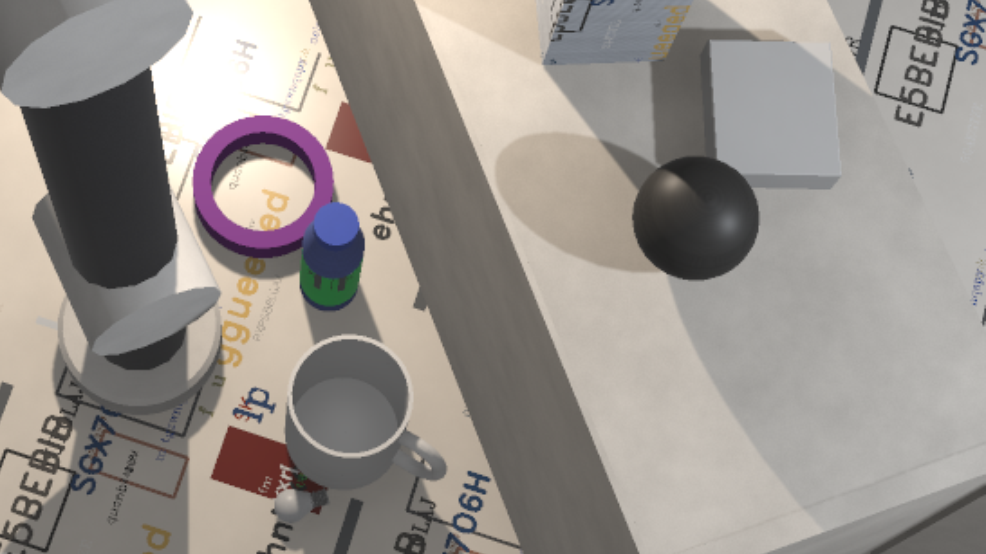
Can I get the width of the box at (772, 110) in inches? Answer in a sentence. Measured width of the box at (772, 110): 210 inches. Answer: 210 inches can't be right. It looks like about 2.9 inches.
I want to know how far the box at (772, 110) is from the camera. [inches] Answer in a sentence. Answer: It's 45 inches away.
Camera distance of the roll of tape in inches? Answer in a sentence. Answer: The depth is 58.3 inches.
